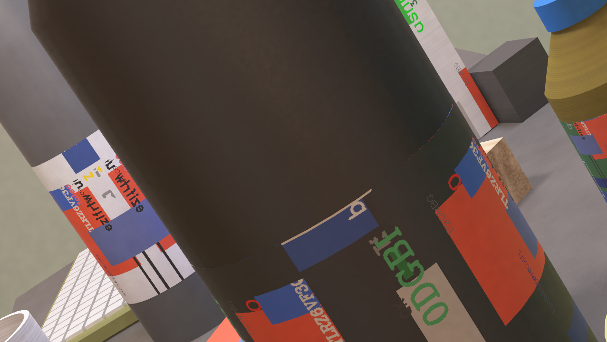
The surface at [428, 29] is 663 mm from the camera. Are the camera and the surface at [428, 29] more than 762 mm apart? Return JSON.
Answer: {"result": false}
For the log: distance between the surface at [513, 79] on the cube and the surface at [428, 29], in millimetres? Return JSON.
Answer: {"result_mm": 55}
